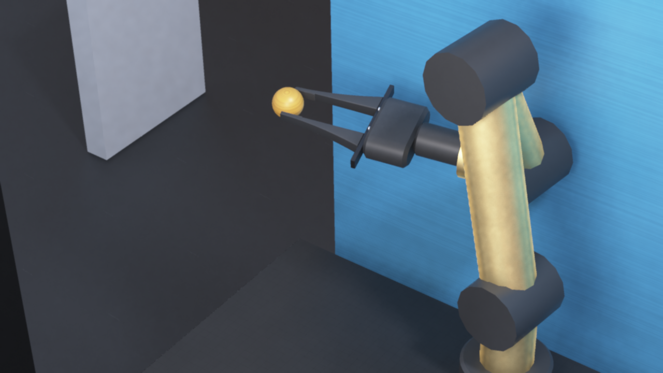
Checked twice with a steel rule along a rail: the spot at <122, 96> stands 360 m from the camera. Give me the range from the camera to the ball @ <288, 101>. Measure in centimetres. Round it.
181 cm
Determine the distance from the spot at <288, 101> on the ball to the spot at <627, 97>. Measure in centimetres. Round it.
41 cm
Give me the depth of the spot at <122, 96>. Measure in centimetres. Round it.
360 m can't be right. It looks like about 362 cm.
